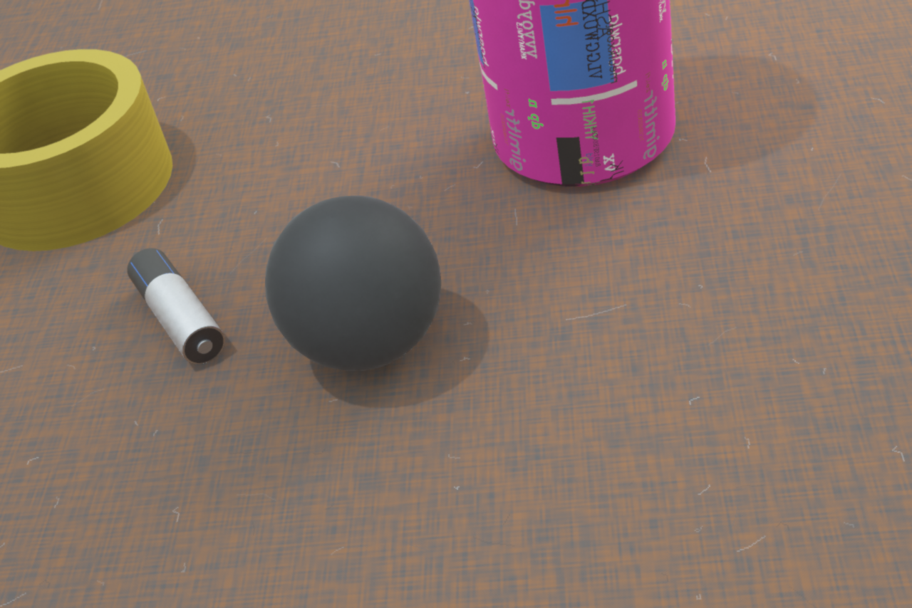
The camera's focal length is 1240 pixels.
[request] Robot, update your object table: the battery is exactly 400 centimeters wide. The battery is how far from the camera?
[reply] Roughly 50.2 centimeters
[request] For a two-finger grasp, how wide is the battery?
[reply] Roughly 1.7 centimeters. The 400 centimeters figure must have the wrong number or unit.
